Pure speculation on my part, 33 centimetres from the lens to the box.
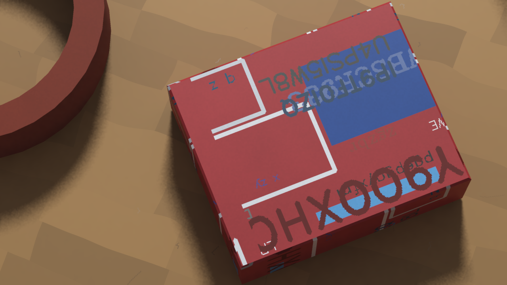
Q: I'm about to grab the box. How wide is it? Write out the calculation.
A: Depth ~ 52.6 cm
Opposite edges: (202, 185), (433, 95)
Apparent size = sqrt((433 - 202)**2 + (185 - 95)**2) = 248 px
Focal length ~ 1520 px
Real size = depth * apparent size / focal length = 52.6 * 248 / 1520 = 8.6 cm
